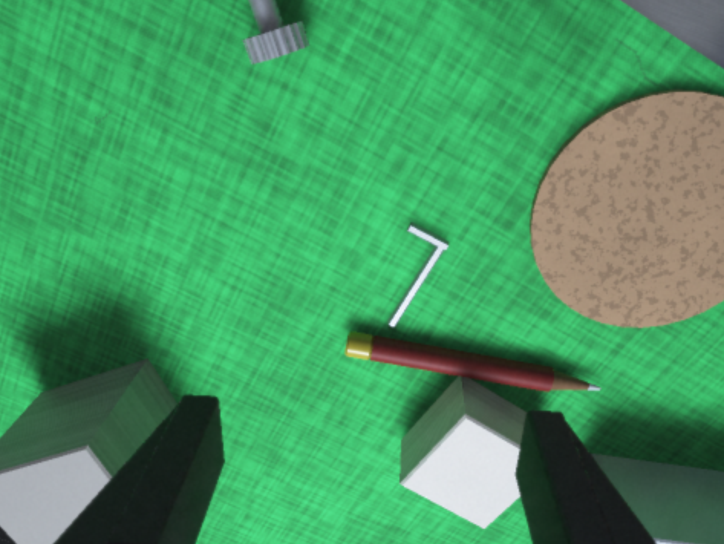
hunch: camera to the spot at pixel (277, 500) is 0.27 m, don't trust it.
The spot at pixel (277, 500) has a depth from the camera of 0.291 m.
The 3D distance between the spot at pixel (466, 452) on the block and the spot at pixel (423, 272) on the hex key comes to 0.072 m.
